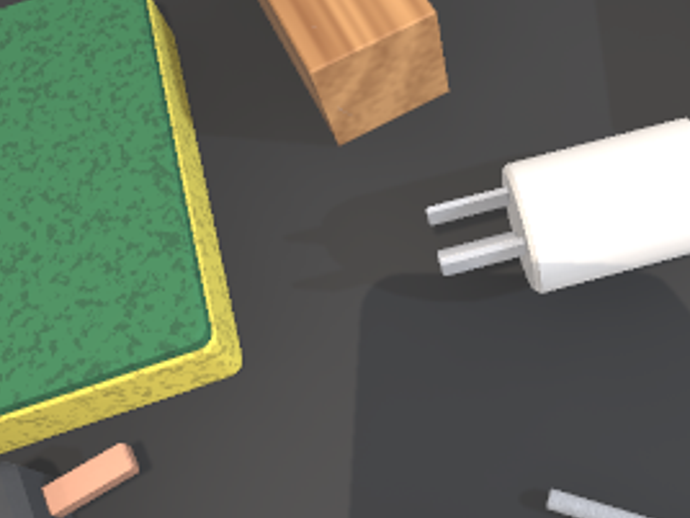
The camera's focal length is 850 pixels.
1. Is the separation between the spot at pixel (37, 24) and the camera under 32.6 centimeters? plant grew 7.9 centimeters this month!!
Yep.
